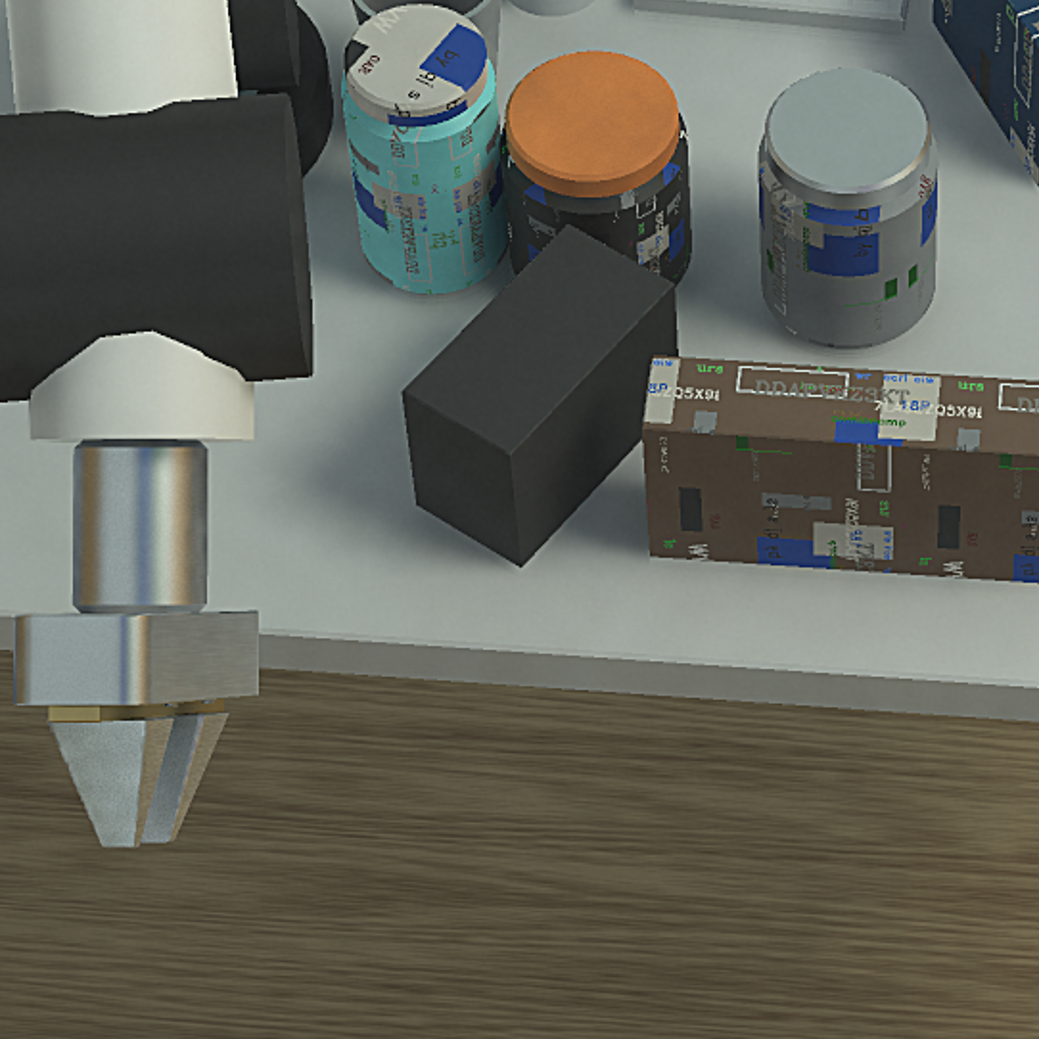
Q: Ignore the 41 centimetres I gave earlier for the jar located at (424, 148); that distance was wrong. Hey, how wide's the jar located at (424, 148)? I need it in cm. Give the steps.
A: Distance from the camera ≈ 196.3 cm
Edges: (349, 156), (498, 141)
Size in pixels = sqrt((498 - 349)^2 + (156 - 141)^2) = 150 px
Focal length ≈ 4460 px
Actual size = distance from the camera * size in pixels / focal length = 196.3 * 150 / 4460 = 6.6 cm
